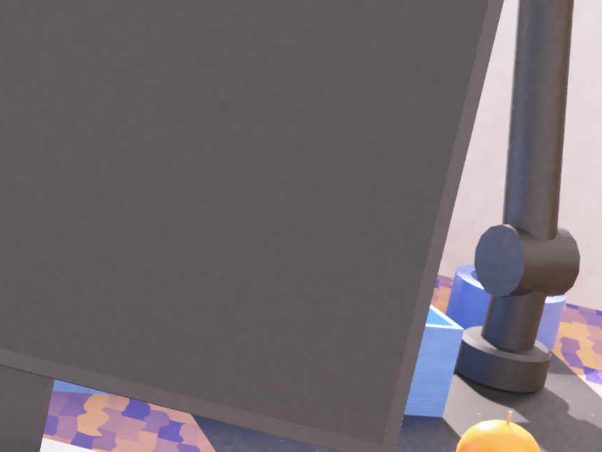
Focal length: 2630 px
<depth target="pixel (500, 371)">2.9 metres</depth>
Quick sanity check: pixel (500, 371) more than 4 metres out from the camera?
No.
